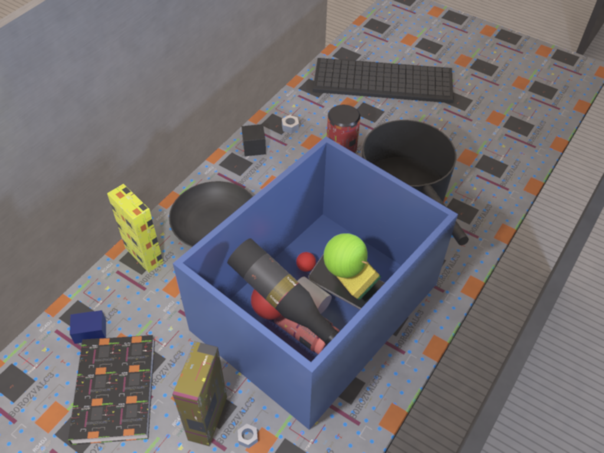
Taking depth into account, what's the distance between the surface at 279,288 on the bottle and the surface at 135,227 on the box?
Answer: 0.318 meters or so.
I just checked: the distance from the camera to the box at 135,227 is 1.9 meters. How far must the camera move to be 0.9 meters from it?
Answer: That comes to 1 meter.
